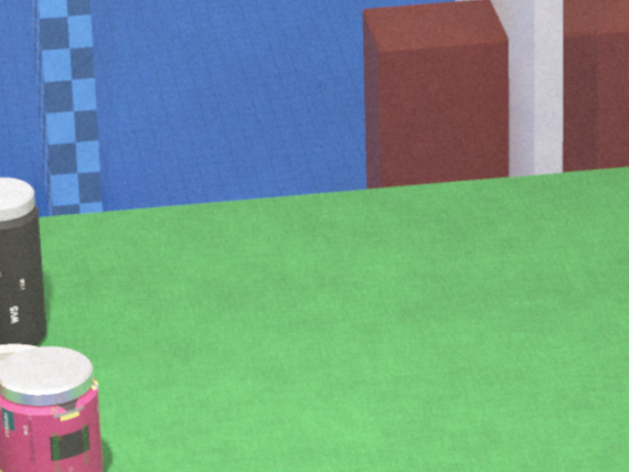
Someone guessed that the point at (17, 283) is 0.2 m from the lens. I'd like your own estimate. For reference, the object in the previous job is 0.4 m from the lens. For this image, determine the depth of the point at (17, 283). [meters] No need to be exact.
about 3.2 m

